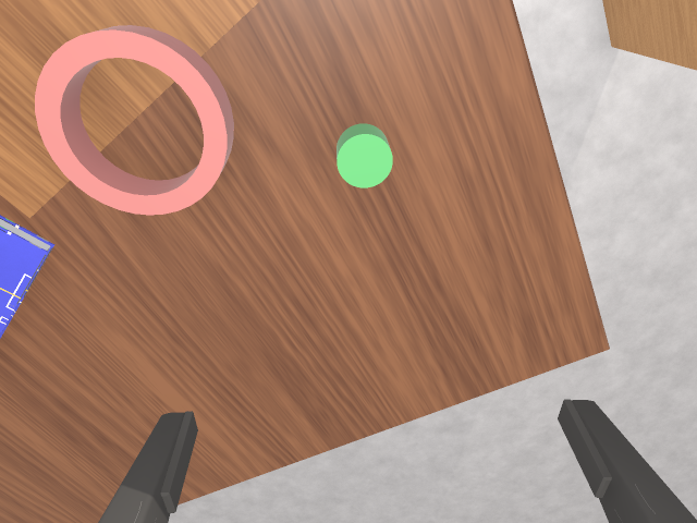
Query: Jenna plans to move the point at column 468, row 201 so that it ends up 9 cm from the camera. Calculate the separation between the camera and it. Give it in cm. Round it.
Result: 33 cm
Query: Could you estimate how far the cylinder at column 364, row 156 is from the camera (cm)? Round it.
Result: 28 cm
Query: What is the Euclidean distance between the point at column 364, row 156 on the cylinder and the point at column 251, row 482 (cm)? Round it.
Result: 151 cm
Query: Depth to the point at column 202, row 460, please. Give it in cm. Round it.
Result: 45 cm
